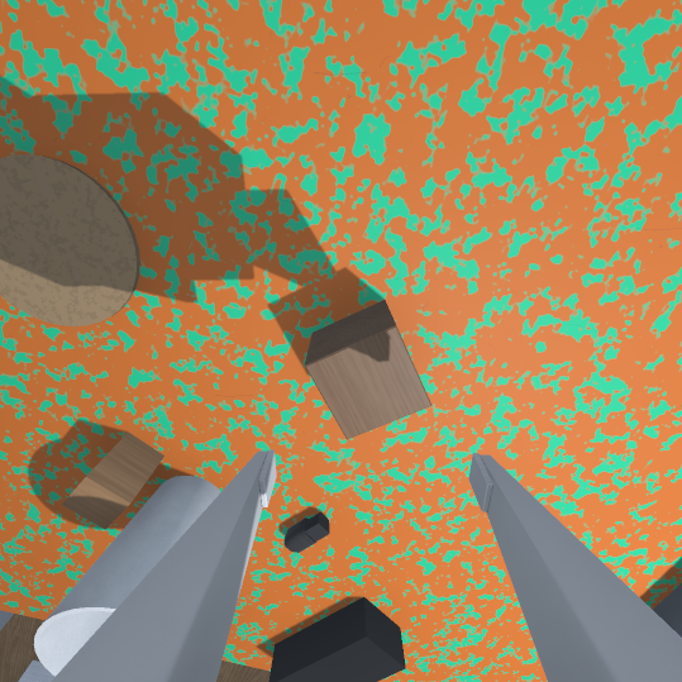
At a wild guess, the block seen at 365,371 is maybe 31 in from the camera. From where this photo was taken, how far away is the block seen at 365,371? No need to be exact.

8 in.

